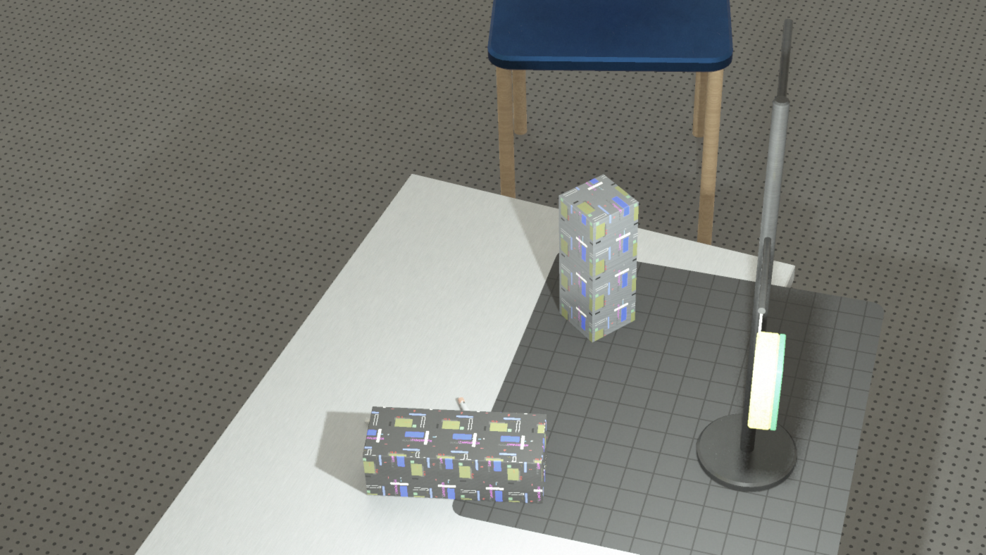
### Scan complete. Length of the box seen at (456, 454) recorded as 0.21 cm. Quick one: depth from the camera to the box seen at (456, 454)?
Around 1.92 m

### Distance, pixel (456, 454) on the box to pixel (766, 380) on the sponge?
Around 0.42 m

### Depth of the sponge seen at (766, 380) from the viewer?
Around 1.65 m

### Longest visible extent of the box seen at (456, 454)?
0.21 cm can't be right. It looks like about 0.21 m.

